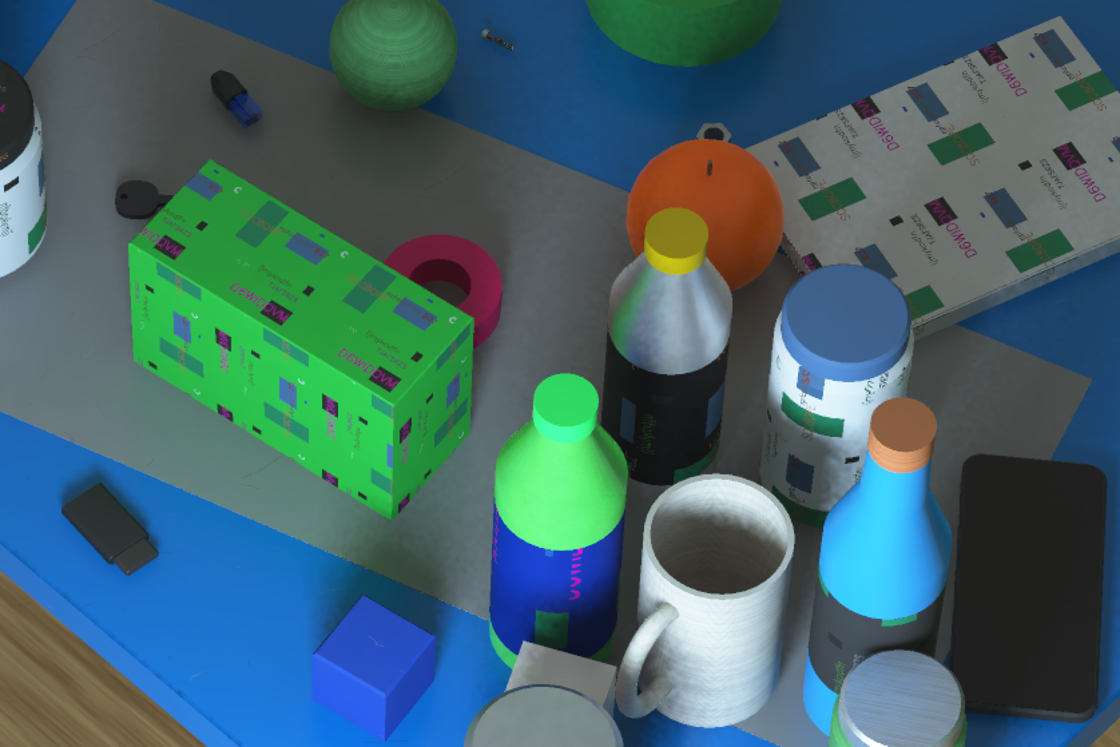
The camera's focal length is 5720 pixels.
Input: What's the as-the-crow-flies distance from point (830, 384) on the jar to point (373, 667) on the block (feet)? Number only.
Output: 0.8
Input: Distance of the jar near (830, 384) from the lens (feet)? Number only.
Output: 8.9
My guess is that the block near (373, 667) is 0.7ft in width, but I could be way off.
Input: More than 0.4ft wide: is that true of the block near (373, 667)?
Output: No
